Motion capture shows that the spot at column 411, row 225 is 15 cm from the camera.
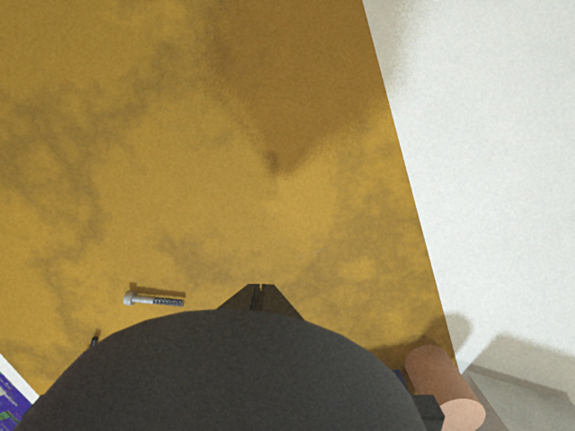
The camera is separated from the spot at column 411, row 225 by 15 cm.
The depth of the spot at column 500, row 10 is 12 cm.
